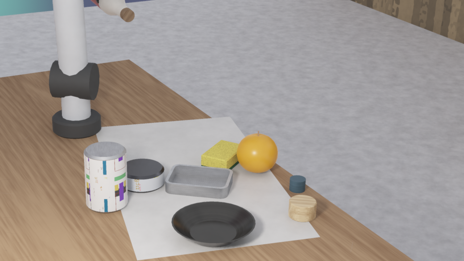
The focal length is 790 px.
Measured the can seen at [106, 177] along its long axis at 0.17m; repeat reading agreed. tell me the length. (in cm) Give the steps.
Physical span = 17.0 cm, as given
Answer: 17.0 cm
